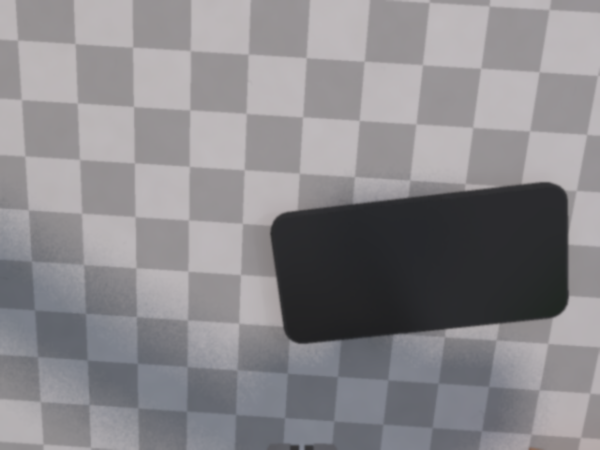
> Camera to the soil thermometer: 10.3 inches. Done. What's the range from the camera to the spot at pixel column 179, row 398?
about 12.2 inches
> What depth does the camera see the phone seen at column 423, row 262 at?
about 10.9 inches
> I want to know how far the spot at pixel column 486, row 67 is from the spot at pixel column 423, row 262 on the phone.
about 4.1 inches
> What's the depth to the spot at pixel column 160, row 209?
about 11.1 inches
